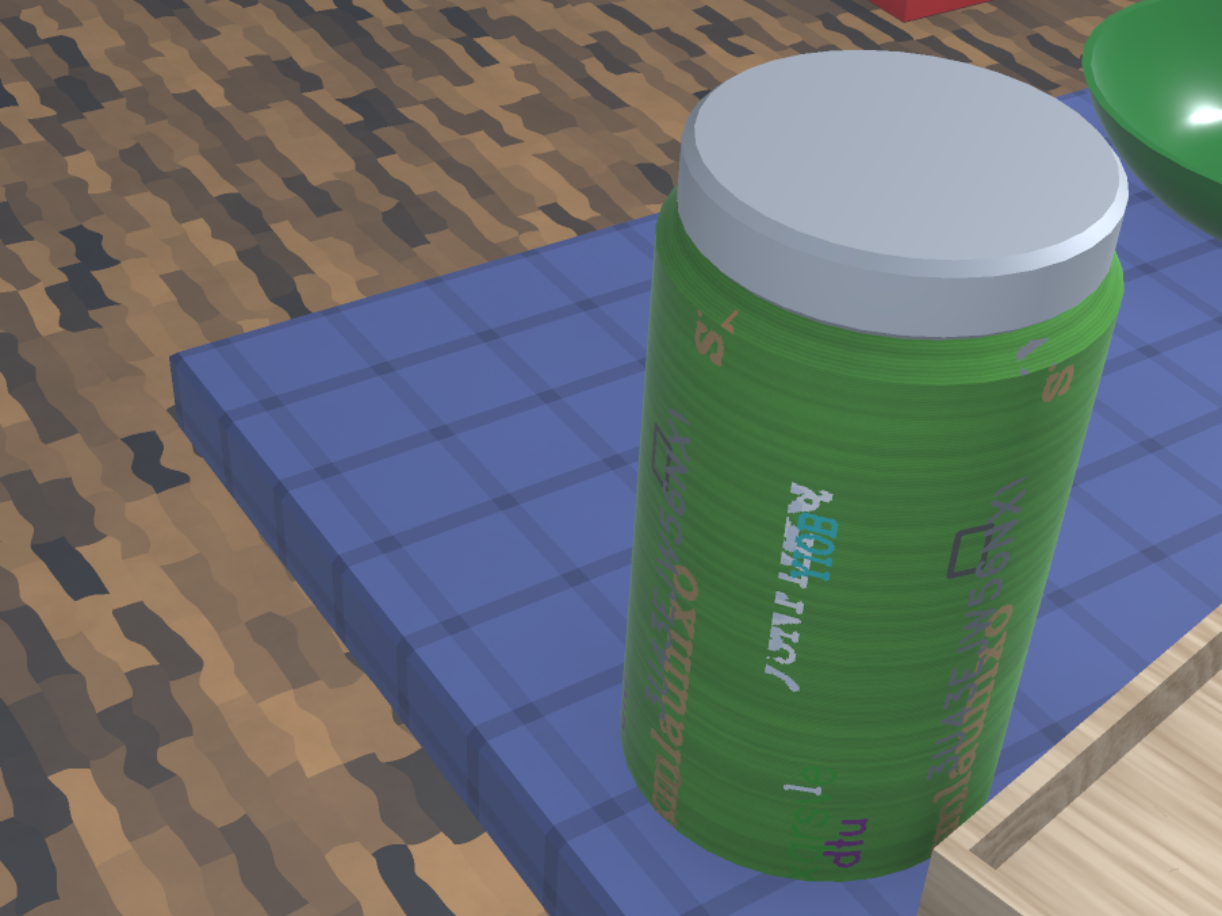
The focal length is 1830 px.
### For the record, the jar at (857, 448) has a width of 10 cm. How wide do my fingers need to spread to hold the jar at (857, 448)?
10 cm

